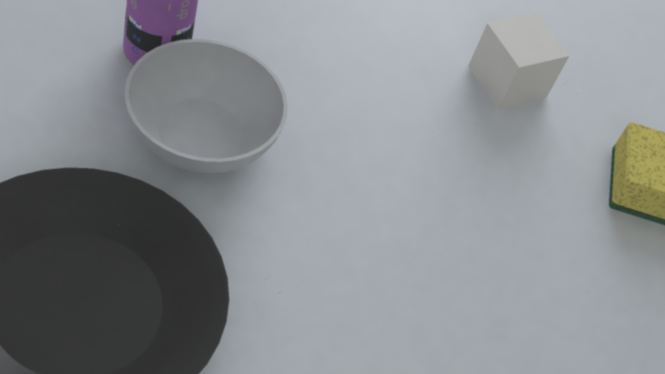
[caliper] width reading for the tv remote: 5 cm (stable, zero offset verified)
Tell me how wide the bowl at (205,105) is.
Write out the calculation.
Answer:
Distance ≈ 79.1 cm
Opposite edges: (126, 106), (287, 106)
Span in the image = 287 - 126 = 161 px
Focal length ≈ 1070 px
Actual span = distance · span in the image / focal length = 79.1 · 161 / 1070 = 11.9 cm
